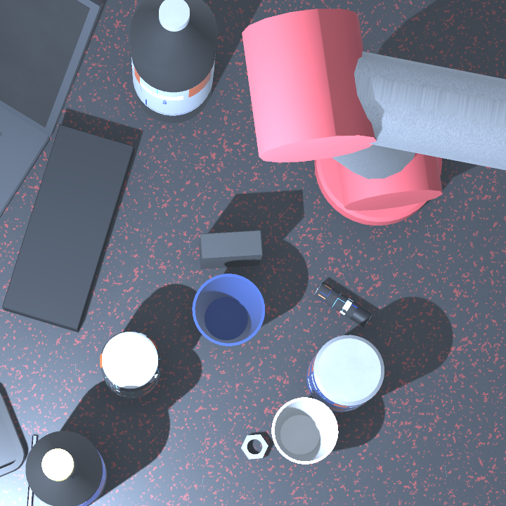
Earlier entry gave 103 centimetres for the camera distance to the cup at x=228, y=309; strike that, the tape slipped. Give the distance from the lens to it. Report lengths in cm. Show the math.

Real span ≈ 7.6 cm
Opposite edges: (192, 309), (264, 309)
Span in the image = 264 − 192 = 72 px
Focal length ≈ 2030 px
Depth = focal length × real span / span in the image = 2030 × 7.6 / 72 = 214.3 cm
